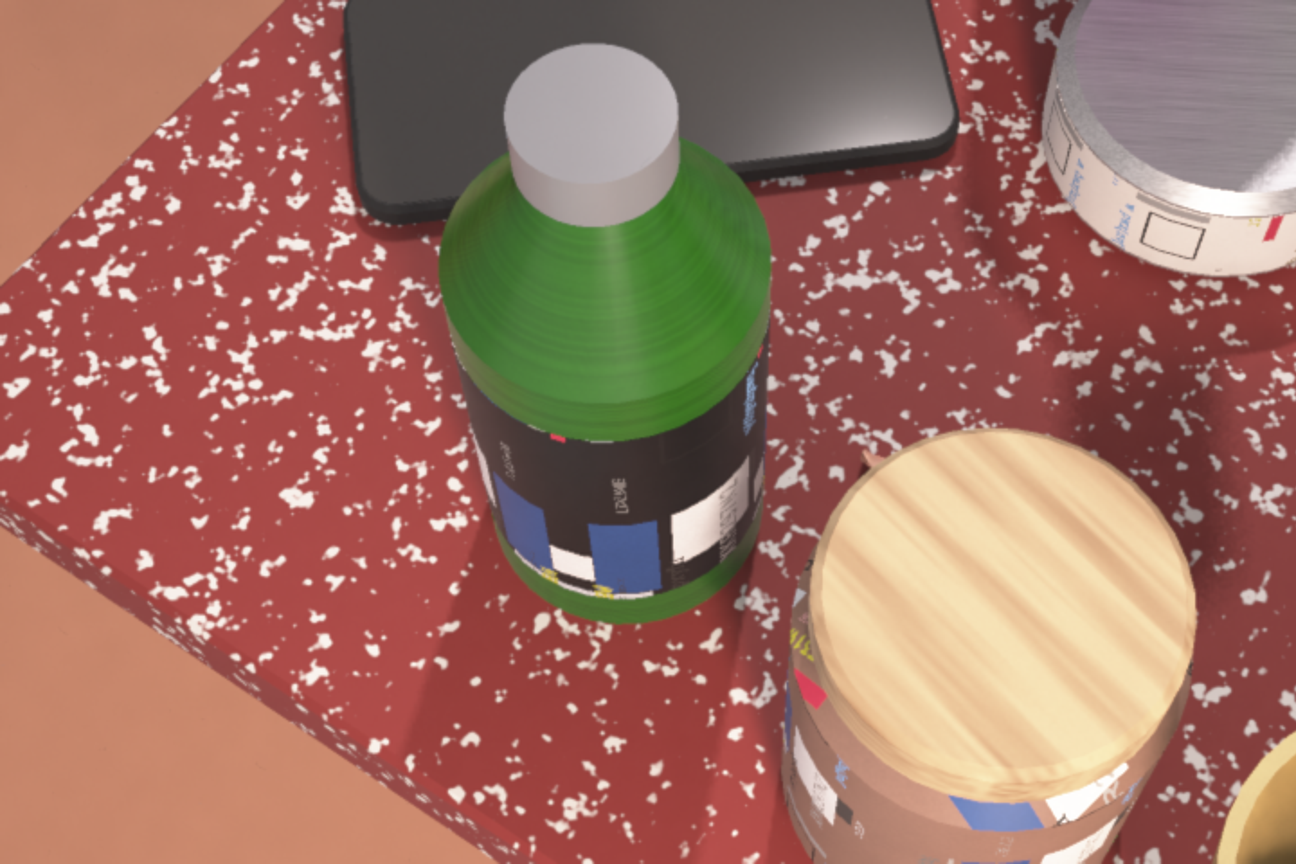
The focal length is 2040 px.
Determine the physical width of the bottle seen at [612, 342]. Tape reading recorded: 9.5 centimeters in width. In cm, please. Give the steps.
Physical size ~ 9.5 cm (given)
No estimate is needed, so the answer is 9.5 cm.
